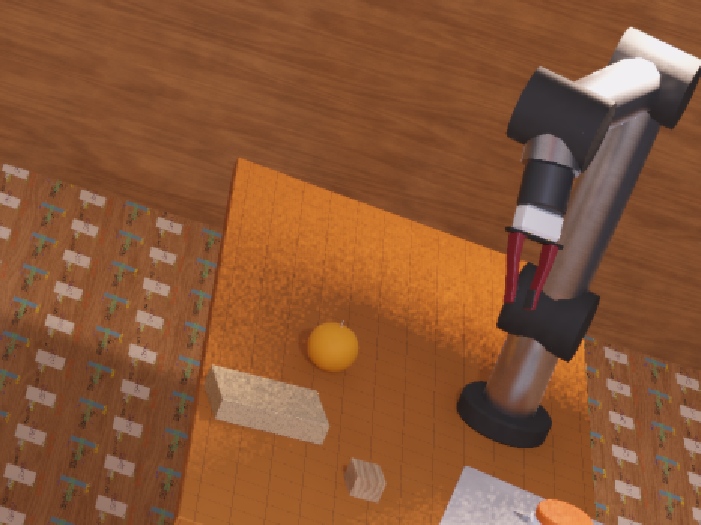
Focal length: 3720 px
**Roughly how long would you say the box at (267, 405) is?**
0.6 feet

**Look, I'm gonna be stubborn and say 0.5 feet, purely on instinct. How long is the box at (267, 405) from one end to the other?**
0.6 feet

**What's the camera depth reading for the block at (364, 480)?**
16.7 feet

